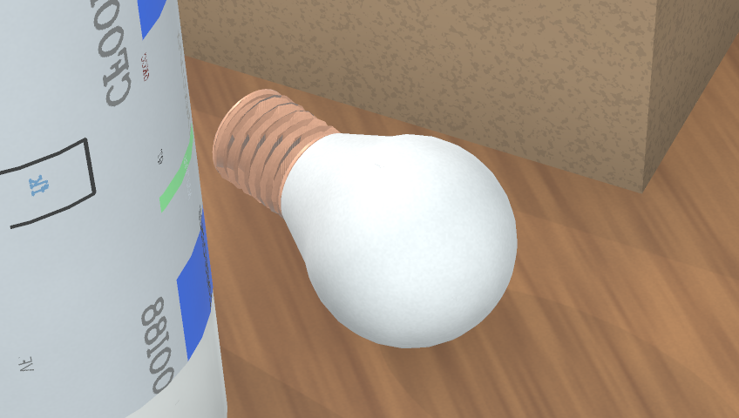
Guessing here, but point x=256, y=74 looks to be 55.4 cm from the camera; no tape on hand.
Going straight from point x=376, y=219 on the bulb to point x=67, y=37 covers 11.8 cm.
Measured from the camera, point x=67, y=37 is 35.3 cm away.
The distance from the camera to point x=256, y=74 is 56.2 cm.
